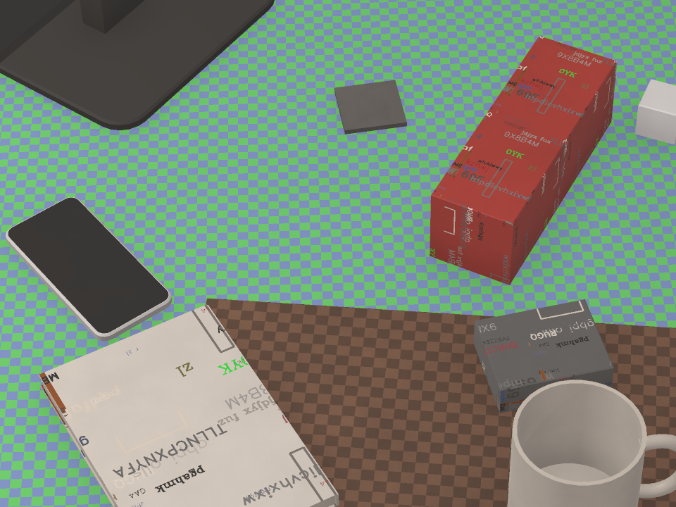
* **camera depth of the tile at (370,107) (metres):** 1.89
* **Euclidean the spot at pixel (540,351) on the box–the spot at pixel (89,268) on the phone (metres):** 0.36
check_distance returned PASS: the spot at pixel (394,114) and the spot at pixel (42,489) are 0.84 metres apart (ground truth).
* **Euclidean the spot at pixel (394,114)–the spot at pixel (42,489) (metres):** 0.84
